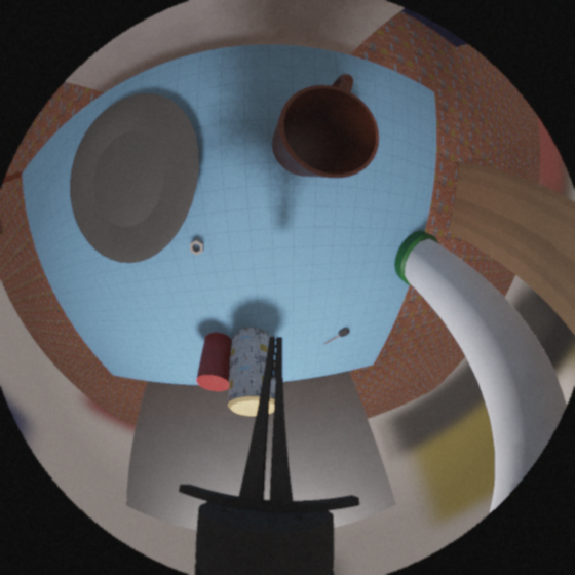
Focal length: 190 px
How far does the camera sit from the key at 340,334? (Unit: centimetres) around 32.1 centimetres
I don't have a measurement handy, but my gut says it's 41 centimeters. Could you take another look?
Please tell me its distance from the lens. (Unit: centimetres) around 32.1 centimetres
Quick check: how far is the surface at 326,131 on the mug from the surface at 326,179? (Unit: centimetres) around 5.5 centimetres
